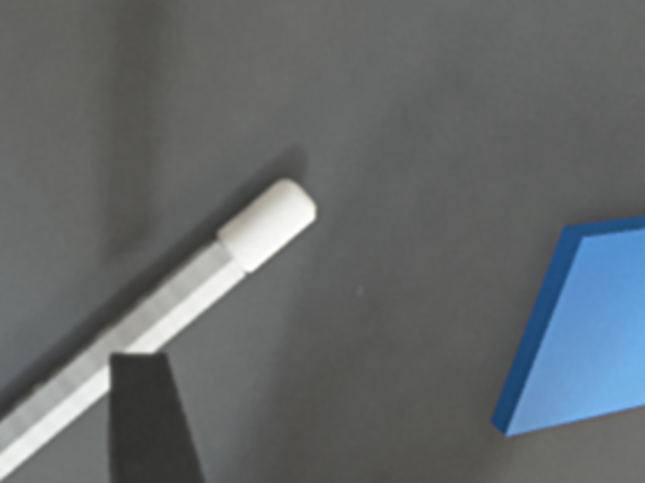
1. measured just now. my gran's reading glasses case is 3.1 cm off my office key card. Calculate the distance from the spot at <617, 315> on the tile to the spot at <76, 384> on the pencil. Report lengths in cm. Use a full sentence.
The direct distance between the spot at <617, 315> on the tile and the spot at <76, 384> on the pencil works out to 11.7 cm.
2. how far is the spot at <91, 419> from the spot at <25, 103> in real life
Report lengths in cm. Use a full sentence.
The vector from the spot at <25, 103> to the spot at <91, 419> has a length of 5.9 cm.
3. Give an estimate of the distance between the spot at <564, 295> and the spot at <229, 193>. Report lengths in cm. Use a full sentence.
A string stretched from the spot at <564, 295> to the spot at <229, 193> would measure 8 cm.
